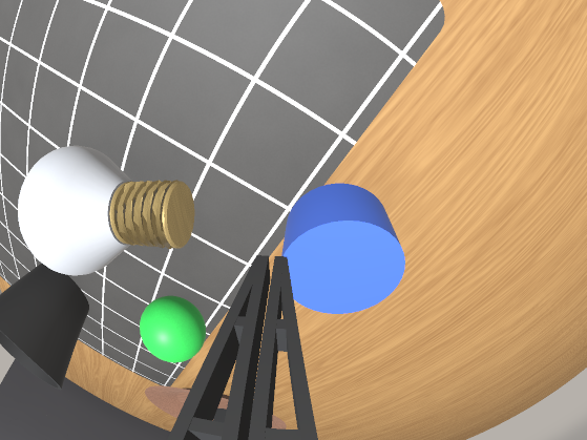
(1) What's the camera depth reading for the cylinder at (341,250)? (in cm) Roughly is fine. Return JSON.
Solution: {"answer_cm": 10}
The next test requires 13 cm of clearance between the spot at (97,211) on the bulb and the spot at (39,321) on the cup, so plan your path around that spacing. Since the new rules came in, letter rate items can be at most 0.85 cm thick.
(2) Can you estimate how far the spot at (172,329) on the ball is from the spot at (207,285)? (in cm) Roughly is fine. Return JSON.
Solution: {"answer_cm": 3}
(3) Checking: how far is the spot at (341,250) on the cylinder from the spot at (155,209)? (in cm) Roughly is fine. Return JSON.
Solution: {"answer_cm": 7}
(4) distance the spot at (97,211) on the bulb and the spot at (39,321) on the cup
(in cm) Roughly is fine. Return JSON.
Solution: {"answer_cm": 14}
